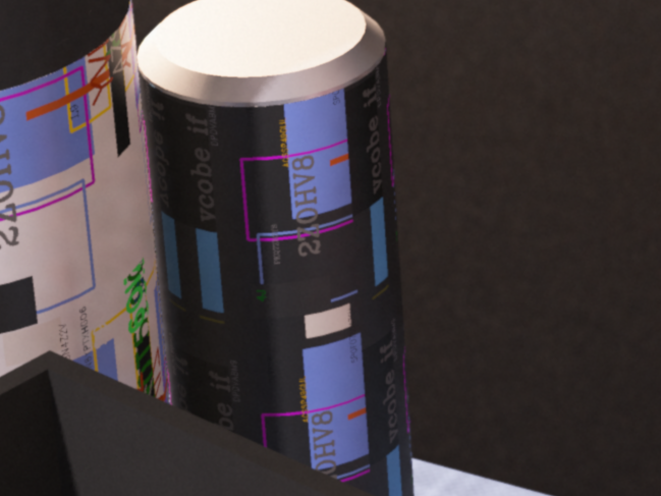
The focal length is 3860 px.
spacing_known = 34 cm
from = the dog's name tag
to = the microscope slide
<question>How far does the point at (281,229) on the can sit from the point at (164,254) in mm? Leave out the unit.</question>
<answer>32</answer>
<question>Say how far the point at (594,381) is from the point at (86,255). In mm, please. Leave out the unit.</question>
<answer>357</answer>
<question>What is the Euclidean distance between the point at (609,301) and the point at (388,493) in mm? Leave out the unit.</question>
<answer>254</answer>
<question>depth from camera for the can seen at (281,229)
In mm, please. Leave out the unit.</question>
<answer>814</answer>
